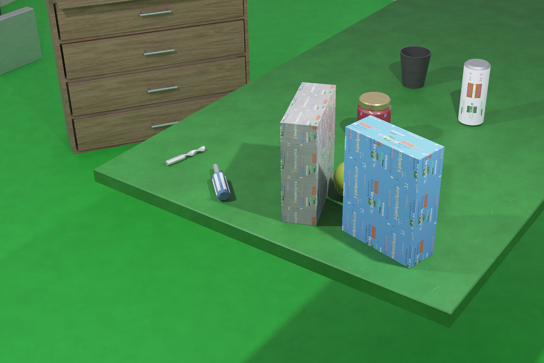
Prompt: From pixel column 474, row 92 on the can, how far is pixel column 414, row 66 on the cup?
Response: Somewhere around 21 centimeters.

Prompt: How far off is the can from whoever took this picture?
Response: 167 centimeters or so.

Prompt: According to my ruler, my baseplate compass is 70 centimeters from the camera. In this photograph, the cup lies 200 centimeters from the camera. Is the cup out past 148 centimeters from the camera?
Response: Yep

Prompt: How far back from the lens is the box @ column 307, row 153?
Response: The depth is 144 centimeters.

